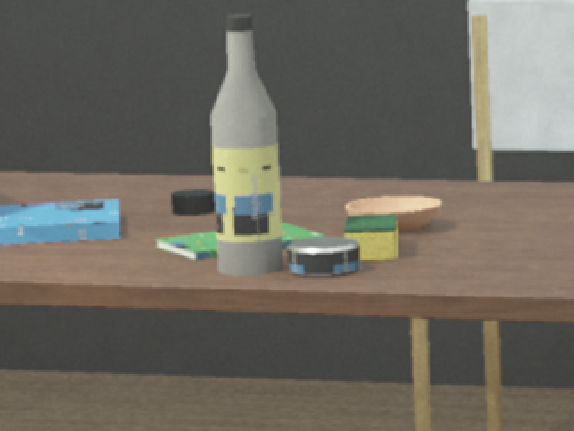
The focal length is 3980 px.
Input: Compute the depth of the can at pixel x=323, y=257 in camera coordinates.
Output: About 15.1 ft
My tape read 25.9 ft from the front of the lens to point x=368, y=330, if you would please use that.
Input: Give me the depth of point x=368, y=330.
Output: 25.9 ft
